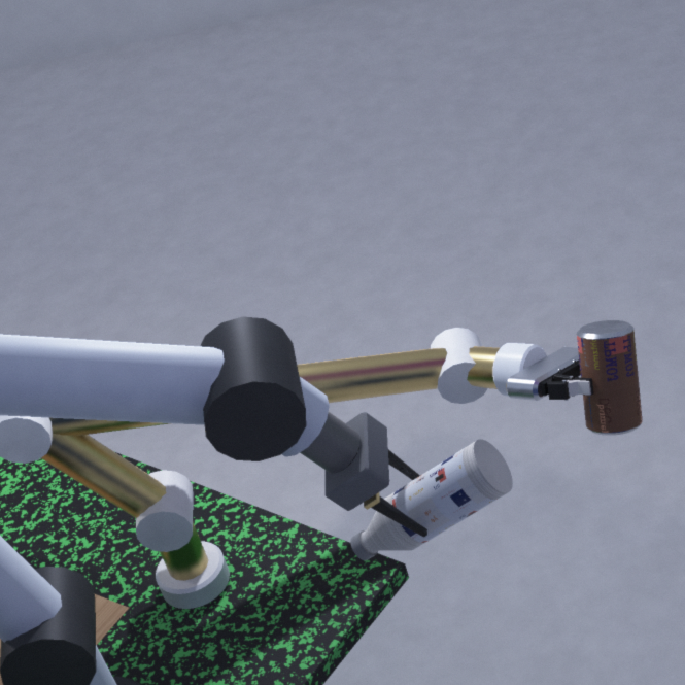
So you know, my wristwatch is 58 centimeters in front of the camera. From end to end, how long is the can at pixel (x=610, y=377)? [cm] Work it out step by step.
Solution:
Distance from the camera ≈ 165.7 cm
Edges: (604, 320), (614, 433)
Apparent size = √((614 - 604)² + (433 - 320)²) = 113 px
Focal length ≈ 1440 px
Physical size = distance from the camera × apparent size / focal length = 165.7 × 113 / 1440 = 13.0 cm
